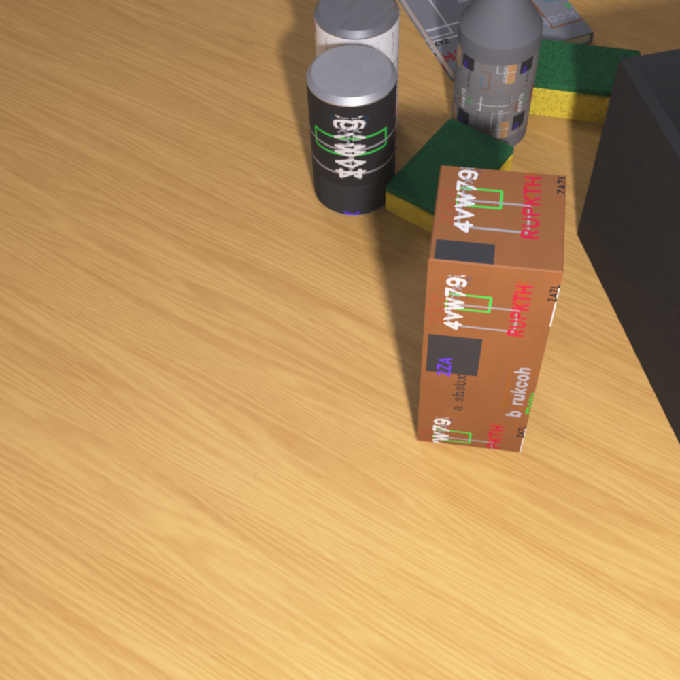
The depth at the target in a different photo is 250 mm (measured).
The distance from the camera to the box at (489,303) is 546 mm.
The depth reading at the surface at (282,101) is 883 mm.
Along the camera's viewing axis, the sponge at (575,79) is 833 mm out.
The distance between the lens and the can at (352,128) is 720 mm.
